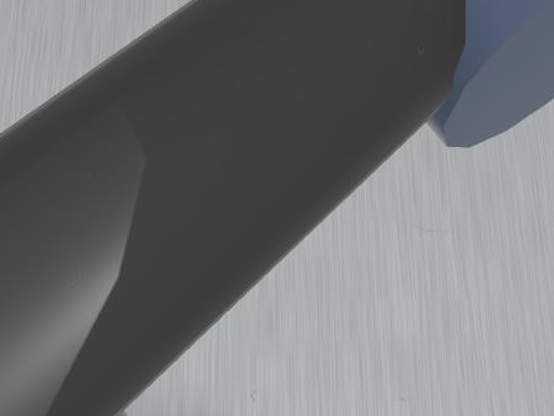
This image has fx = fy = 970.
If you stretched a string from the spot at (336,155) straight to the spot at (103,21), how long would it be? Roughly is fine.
About 35 cm
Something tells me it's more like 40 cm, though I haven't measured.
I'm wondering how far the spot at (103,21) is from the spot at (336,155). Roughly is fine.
About 35 cm
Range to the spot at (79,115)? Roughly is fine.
About 21 cm
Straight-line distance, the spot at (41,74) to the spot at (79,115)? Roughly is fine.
About 34 cm
